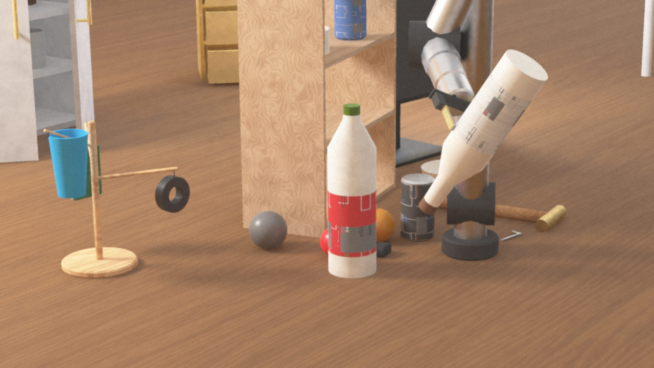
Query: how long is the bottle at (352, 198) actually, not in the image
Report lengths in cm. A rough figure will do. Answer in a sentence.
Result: The span of the bottle at (352, 198) along its longest direction is 32 cm.
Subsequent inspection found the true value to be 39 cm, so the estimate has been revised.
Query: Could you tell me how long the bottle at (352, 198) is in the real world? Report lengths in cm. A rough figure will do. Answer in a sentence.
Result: The overall length of the bottle at (352, 198) works out to 39 cm.
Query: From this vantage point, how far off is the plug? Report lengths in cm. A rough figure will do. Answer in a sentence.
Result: The distance between the lens and the plug is 326 cm.
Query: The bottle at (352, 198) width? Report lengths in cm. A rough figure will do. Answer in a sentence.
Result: In reality, the bottle at (352, 198) is 11 cm wide.
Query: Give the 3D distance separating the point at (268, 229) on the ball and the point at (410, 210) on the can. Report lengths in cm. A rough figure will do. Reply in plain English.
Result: Straight-line distance, the point at (268, 229) on the ball to the point at (410, 210) on the can: 35 cm.
